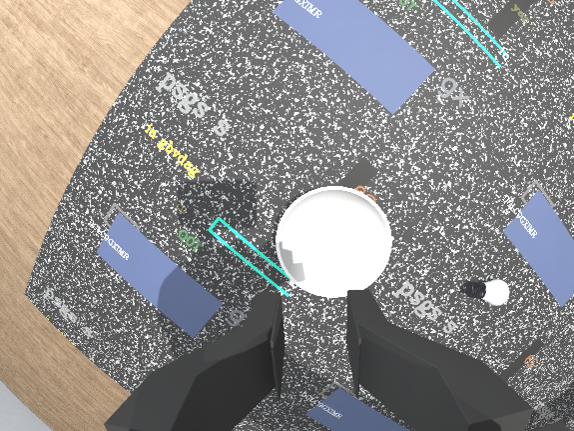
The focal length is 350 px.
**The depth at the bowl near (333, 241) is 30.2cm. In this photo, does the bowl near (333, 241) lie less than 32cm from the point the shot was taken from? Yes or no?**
Yes

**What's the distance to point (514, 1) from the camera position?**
23.6cm from the camera.

